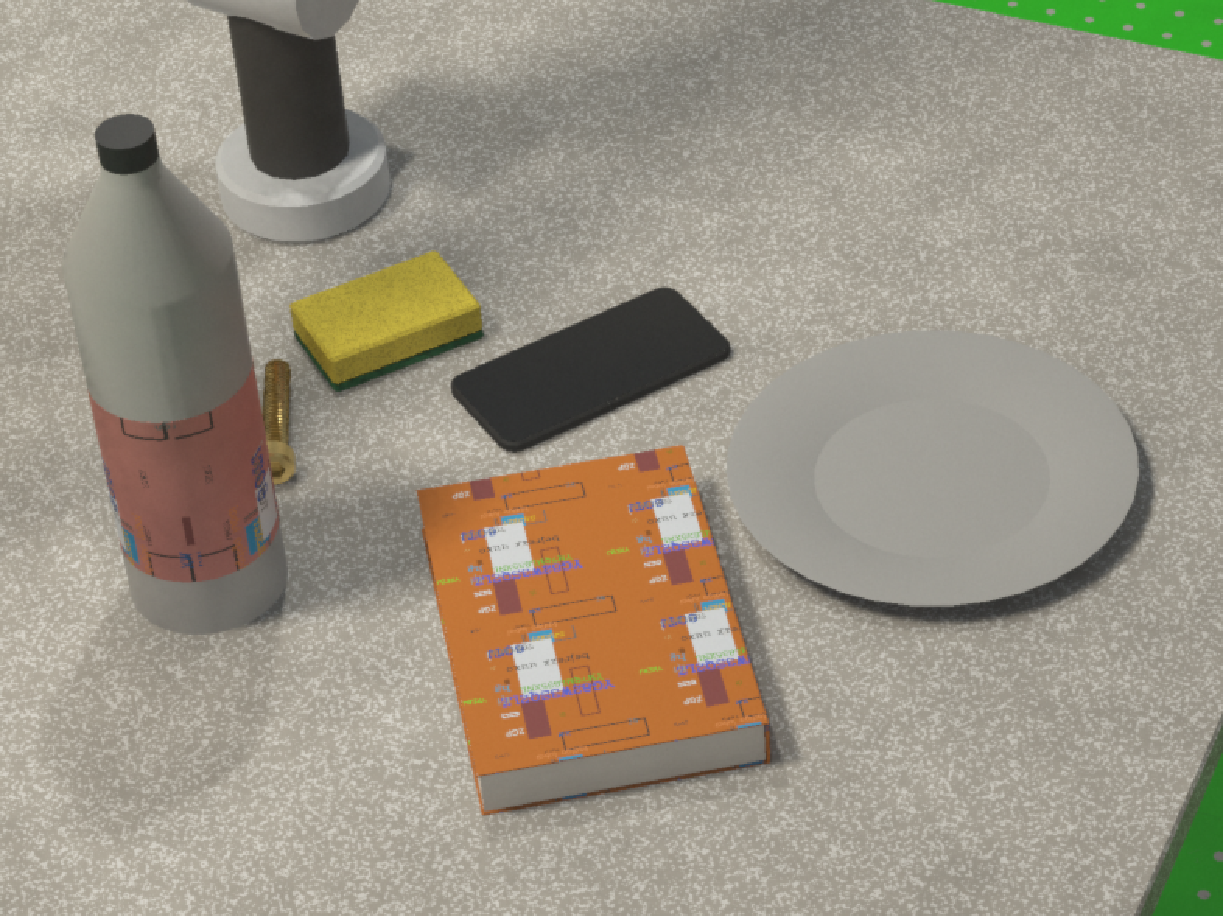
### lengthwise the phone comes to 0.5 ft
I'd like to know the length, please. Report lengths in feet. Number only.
0.5

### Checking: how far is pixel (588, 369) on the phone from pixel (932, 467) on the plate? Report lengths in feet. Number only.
0.7

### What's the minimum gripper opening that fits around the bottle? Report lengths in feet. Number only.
0.3

